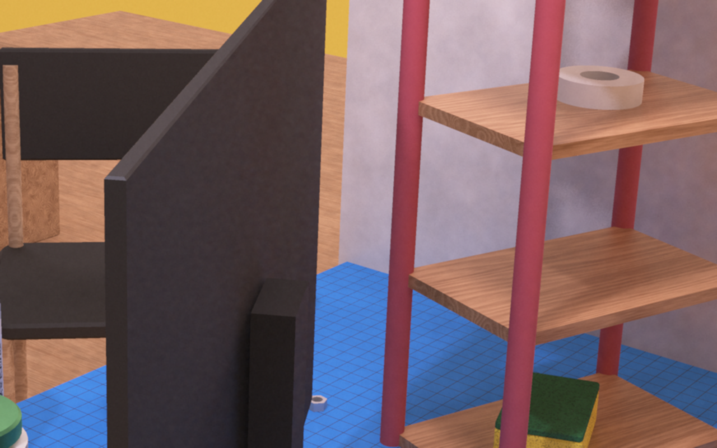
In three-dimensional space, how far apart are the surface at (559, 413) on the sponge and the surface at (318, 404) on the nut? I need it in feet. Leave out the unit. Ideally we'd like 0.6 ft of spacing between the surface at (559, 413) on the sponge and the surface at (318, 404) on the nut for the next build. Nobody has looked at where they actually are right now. 0.7
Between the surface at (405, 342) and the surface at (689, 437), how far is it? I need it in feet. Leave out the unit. 0.9
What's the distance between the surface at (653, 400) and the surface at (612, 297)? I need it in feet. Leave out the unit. 0.7
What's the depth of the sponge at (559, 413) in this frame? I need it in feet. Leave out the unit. 4.1
